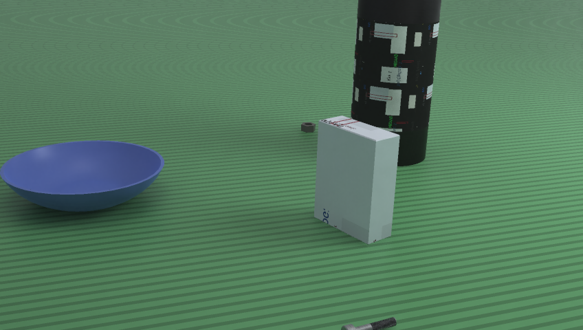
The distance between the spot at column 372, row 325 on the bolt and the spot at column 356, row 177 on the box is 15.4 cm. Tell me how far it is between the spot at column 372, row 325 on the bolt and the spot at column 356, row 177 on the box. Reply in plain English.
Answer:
Between the spot at column 372, row 325 on the bolt and the spot at column 356, row 177 on the box, the distance is 15.4 cm.
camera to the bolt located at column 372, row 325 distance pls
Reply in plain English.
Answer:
The bolt located at column 372, row 325 is at a depth of 45.3 cm.
